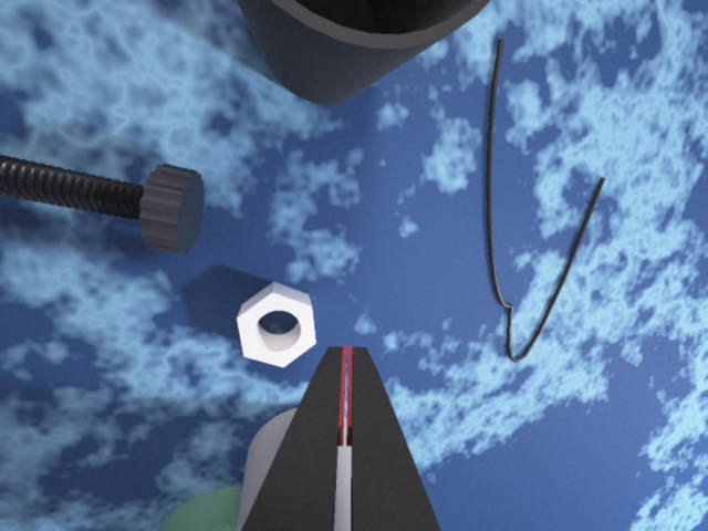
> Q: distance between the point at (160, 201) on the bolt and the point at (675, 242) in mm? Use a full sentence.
The point at (160, 201) on the bolt and the point at (675, 242) are 375 millimeters apart.
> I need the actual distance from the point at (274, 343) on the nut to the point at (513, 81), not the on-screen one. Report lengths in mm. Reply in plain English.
Straight-line distance, the point at (274, 343) on the nut to the point at (513, 81): 215 millimeters.
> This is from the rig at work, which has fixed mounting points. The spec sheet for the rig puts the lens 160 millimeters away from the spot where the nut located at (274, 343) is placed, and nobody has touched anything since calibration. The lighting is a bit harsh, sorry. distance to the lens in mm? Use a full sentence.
The distance from the camera to the nut located at (274, 343) is 160 millimeters.
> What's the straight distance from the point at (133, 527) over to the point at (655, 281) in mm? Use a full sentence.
The straight-line distance between the point at (133, 527) and the point at (655, 281) is 439 millimeters.
